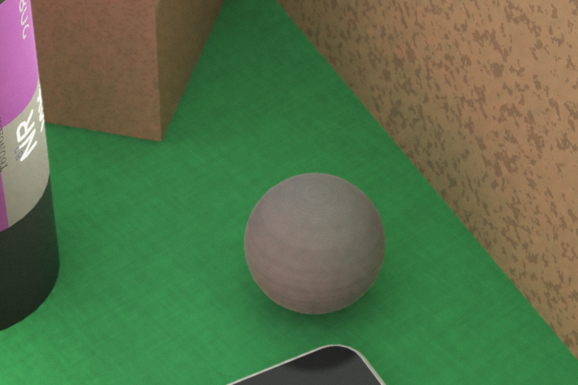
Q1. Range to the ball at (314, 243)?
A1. 46.5 cm

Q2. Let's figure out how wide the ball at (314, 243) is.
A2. 4.2 cm

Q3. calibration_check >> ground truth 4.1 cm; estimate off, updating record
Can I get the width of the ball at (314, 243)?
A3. 4.1 cm

